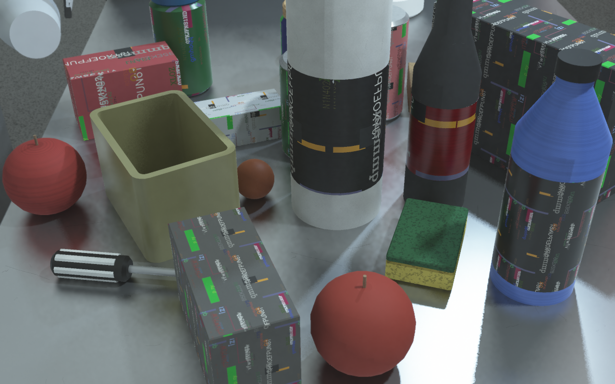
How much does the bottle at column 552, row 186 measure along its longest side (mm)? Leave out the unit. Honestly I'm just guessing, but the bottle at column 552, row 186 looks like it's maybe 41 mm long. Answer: 209
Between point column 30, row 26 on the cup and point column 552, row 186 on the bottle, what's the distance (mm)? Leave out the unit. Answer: 620
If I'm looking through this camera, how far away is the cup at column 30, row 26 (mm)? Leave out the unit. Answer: 839
